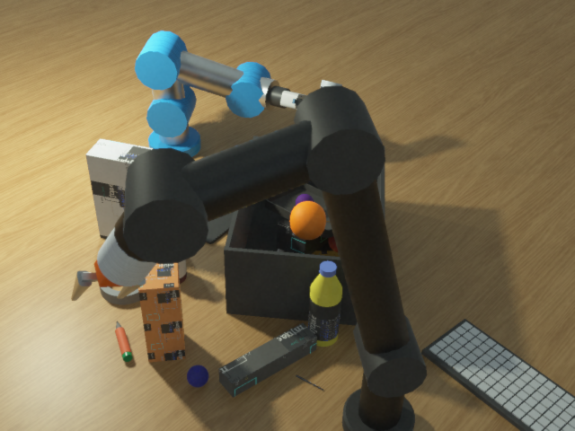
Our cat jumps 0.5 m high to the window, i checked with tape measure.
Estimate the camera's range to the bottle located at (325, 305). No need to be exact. approx. 1.4 m
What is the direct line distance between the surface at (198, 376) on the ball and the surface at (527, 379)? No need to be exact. approx. 0.6 m
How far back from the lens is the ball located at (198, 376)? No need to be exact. approx. 1.3 m
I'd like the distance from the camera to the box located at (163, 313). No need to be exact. approx. 1.3 m
